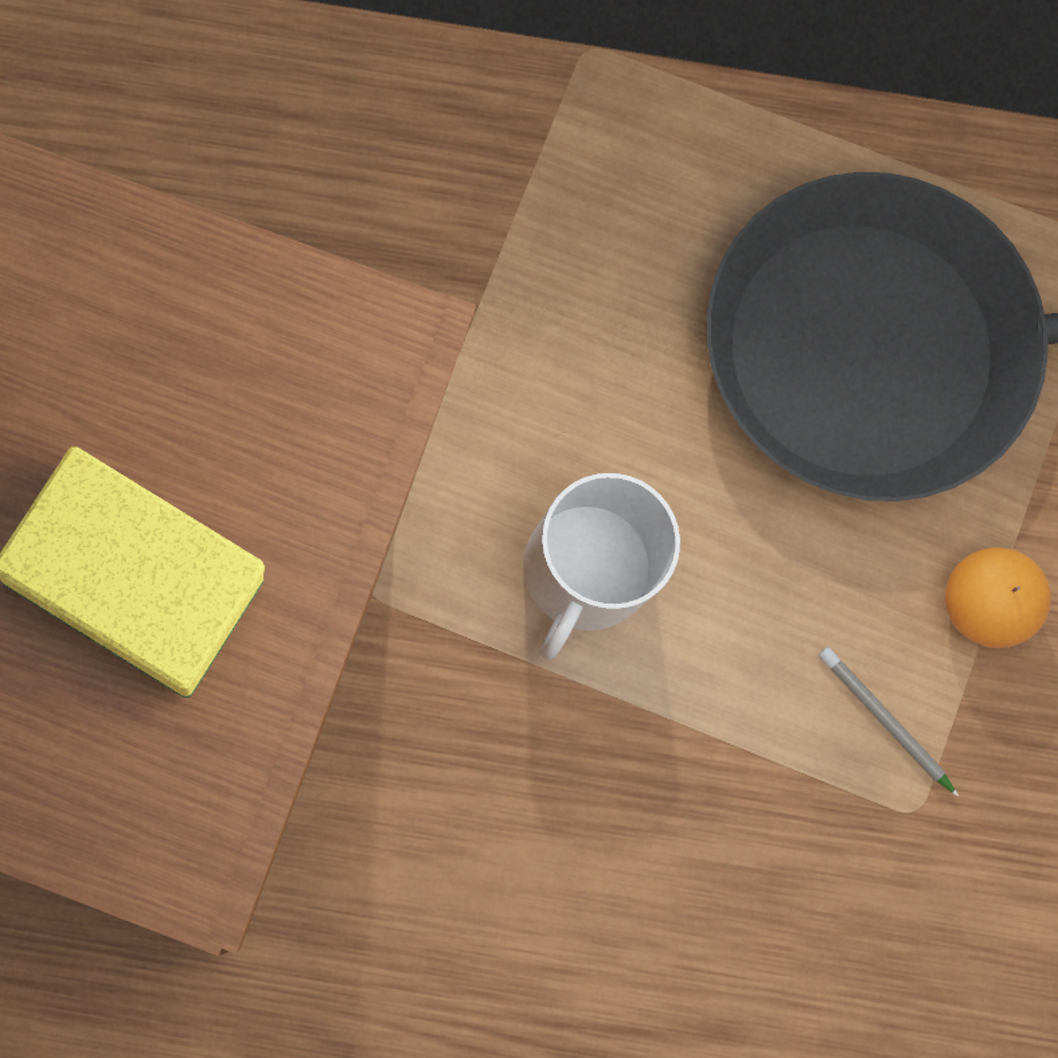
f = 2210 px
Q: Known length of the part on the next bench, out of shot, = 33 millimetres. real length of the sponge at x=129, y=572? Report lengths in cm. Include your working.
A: Distance ≈ 94.6 cm
Opposite edges: (29, 508), (230, 634)
Apparent span = √((230 − 29)² + (634 − 508)²) = 237 px
Actual span = distance × apparent span / focal length = 94.6 × 237 / 2210 = 10.1 cm
